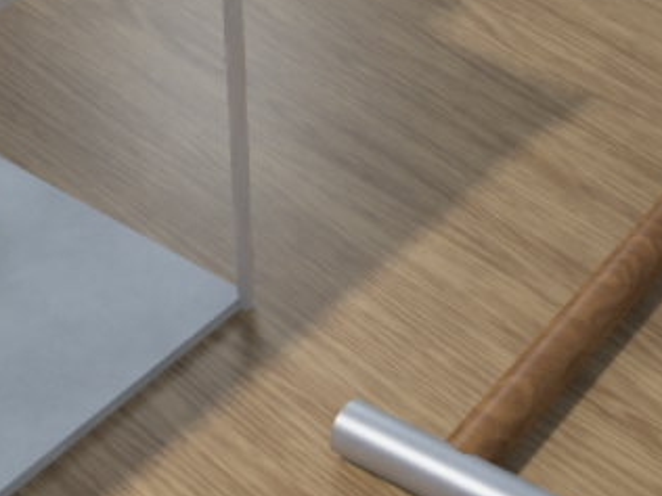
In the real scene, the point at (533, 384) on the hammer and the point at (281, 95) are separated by 28 cm, point to point.
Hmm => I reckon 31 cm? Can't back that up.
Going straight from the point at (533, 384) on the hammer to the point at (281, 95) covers 28 cm.
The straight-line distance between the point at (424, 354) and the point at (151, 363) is 13 cm.
